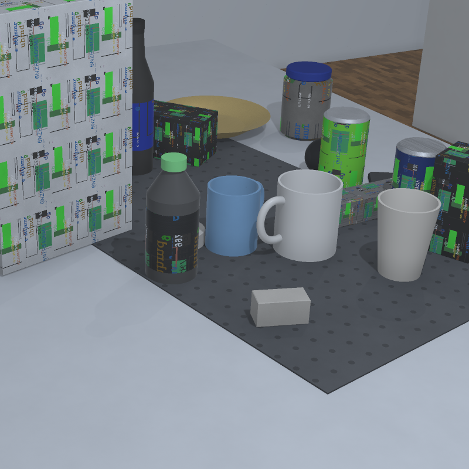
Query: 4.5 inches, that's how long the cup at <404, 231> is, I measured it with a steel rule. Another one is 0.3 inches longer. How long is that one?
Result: That would be 4.8 inches.
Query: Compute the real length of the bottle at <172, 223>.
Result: 6.3 inches.
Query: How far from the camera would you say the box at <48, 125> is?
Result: It's 44.4 inches away.
